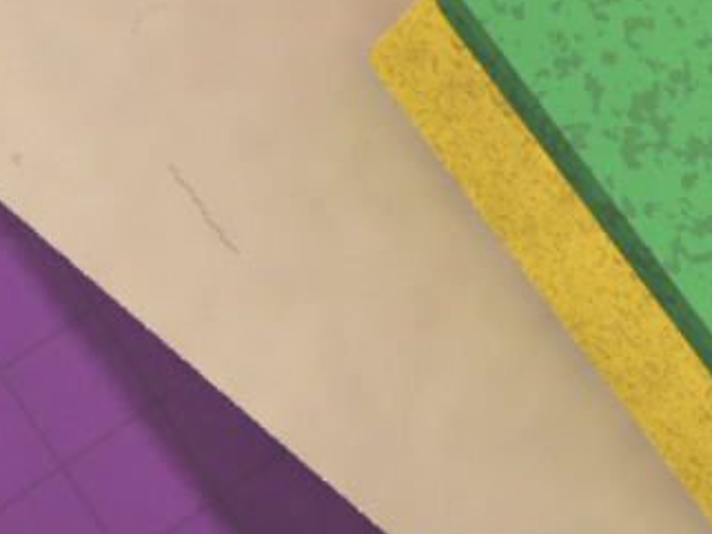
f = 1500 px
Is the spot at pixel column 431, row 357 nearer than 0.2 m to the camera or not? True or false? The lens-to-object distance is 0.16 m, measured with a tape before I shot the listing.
True.
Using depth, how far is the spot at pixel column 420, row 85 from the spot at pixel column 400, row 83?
0.004 m.
